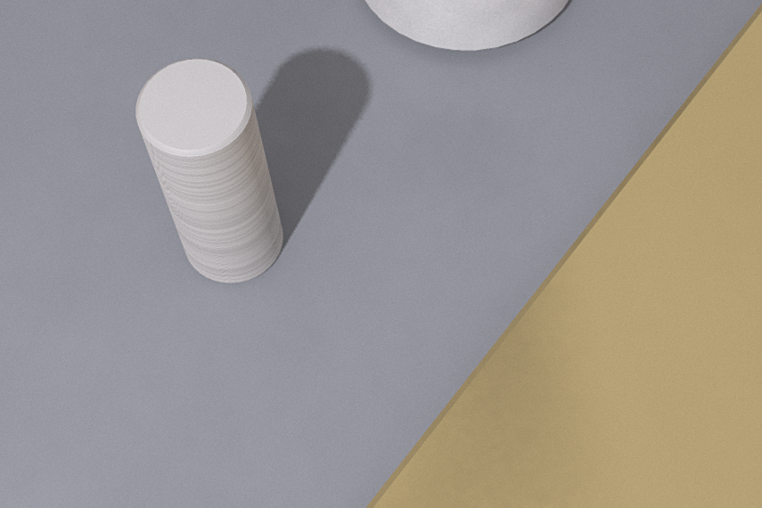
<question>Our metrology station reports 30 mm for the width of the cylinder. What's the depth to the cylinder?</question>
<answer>The range from the camera to the cylinder is 387 mm.</answer>
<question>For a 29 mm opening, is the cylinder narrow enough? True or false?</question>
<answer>false</answer>
